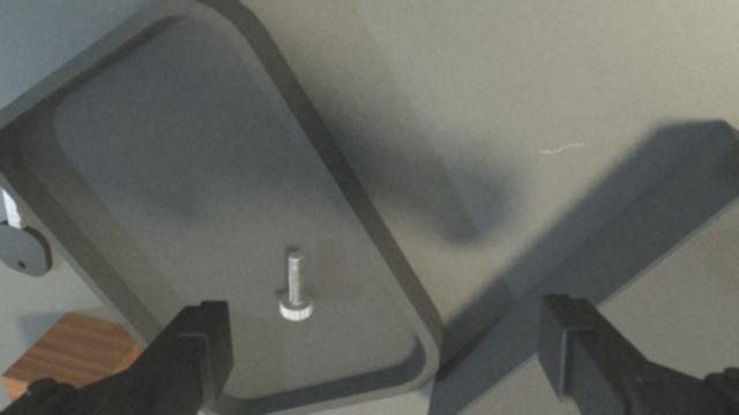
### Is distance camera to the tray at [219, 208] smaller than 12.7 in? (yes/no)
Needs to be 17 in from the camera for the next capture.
yes

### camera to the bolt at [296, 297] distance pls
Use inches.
8.2 in

